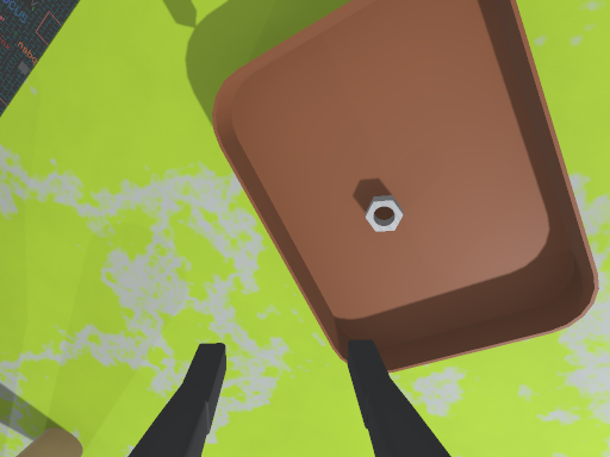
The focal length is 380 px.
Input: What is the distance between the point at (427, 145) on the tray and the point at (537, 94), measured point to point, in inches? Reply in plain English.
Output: They're about 2.3 inches apart.
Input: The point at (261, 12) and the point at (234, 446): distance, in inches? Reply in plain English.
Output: It comes to 13.9 inches.
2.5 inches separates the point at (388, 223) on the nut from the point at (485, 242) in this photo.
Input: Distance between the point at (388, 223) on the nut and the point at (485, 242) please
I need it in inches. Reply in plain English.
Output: It comes to 2.5 inches.
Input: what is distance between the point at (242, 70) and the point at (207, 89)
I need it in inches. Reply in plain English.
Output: Straight line: 1.8 inches.
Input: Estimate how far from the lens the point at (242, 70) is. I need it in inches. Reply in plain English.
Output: 8.2 inches.
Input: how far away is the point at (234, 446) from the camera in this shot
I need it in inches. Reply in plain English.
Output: It's 14.7 inches away.
